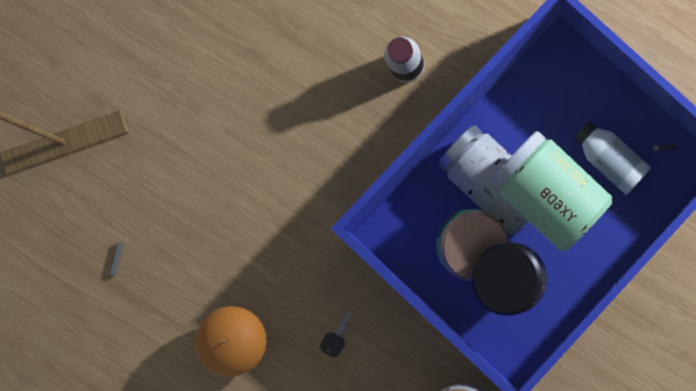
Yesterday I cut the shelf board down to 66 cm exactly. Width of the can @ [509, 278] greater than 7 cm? yes
